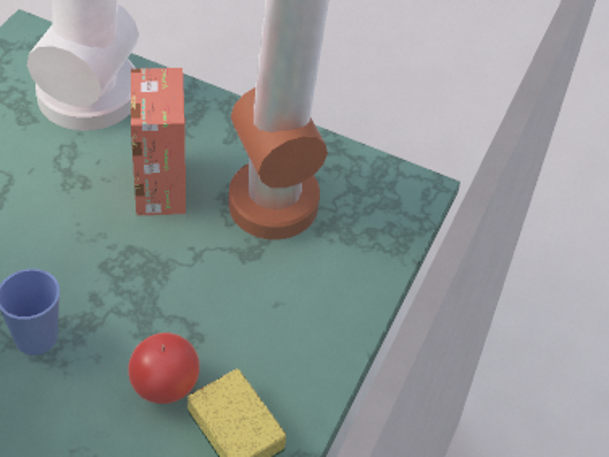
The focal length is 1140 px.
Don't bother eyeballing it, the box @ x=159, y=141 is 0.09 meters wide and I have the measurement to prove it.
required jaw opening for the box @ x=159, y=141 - 0.09 meters
